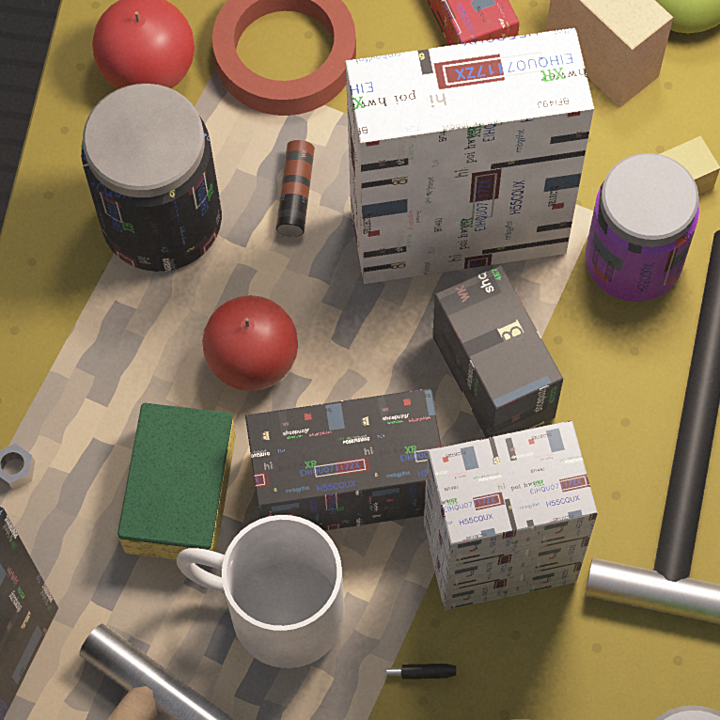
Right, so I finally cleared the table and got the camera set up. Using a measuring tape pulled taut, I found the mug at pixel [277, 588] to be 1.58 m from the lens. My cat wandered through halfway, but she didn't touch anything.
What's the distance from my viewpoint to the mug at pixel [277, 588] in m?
The depth is 1.58 m.
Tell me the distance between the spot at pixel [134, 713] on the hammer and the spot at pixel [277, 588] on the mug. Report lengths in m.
I get 0.15 m.
